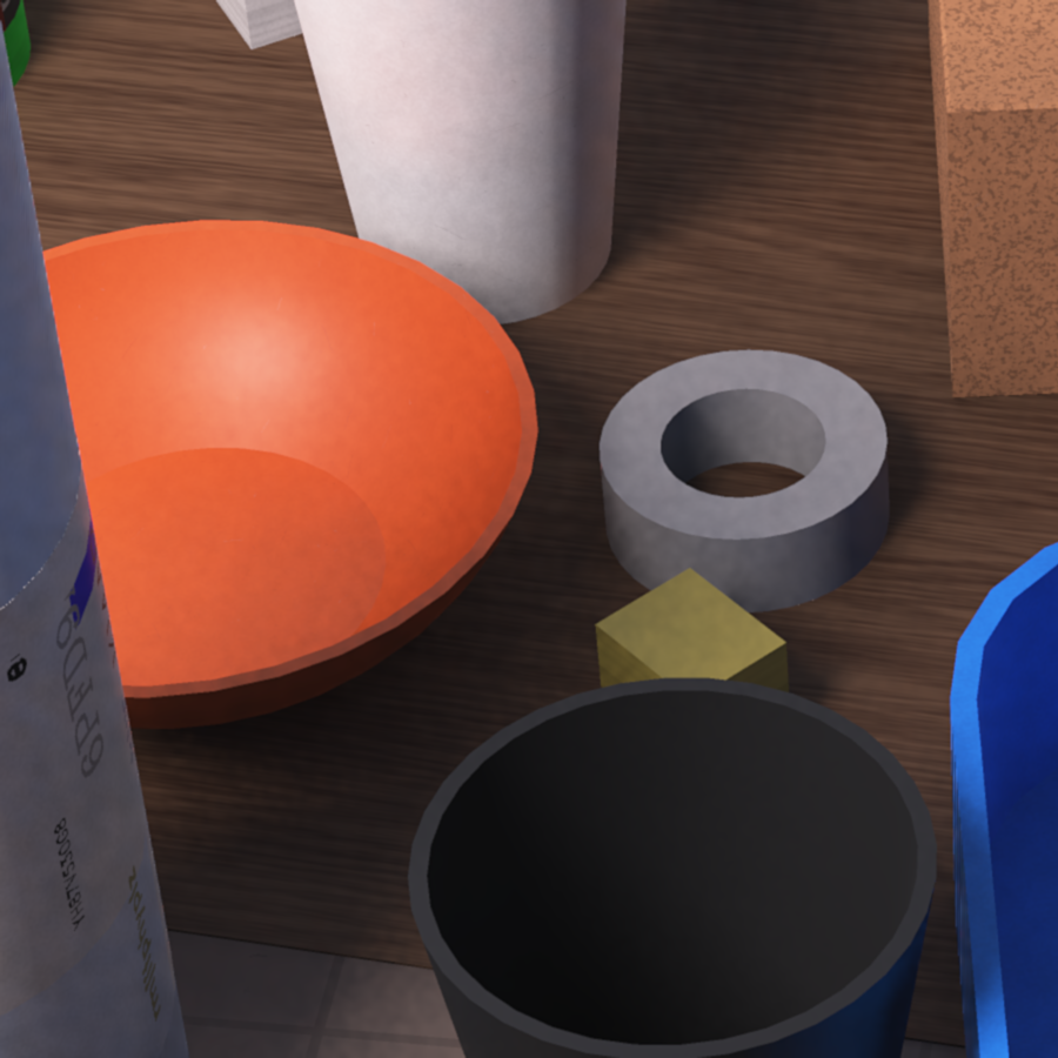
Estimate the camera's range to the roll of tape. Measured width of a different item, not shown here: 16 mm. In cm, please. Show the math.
Actual span ≈ 5.5 cm
Opposite edges: (602, 486), (887, 476)
Apparent span = √((887 − 602)² + (486 − 476)²) = 285 px
Focal length ≈ 4830 px
Distance = focal length × actual span ÷ apparent span = 4830 × 5.5 ÷ 285 = 93.2 cm
